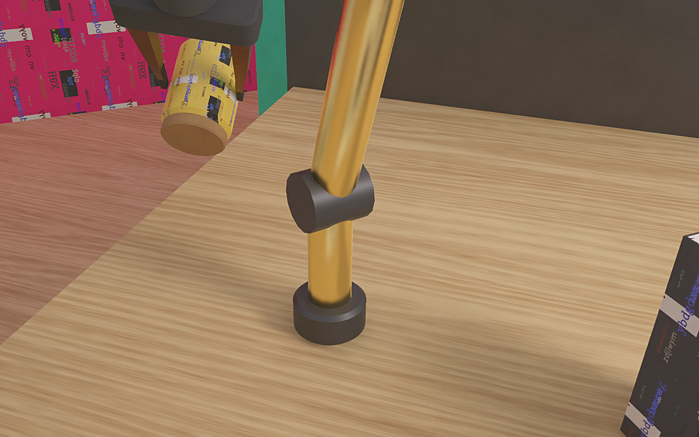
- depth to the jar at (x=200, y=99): 75.4 cm
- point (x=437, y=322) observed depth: 65.3 cm
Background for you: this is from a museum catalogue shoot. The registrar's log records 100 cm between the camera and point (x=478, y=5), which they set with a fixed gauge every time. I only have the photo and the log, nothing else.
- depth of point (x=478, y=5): 100 cm
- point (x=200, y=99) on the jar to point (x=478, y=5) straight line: 49.2 cm
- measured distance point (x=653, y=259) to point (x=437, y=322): 27 cm
